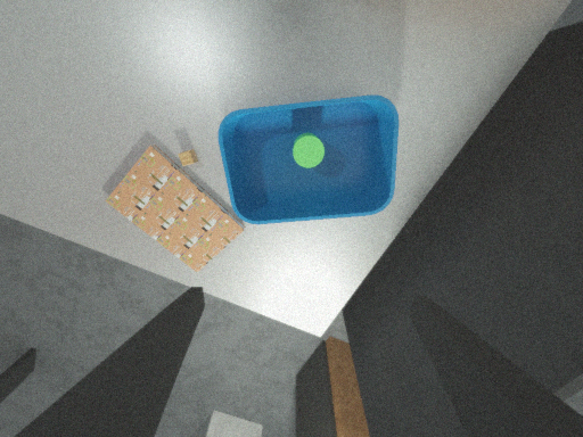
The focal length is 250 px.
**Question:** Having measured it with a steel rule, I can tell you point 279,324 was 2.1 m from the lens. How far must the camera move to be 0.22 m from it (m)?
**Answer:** Going by the figure you gave, it's 1.88 m.

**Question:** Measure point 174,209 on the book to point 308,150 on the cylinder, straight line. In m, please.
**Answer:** I get 0.38 m.

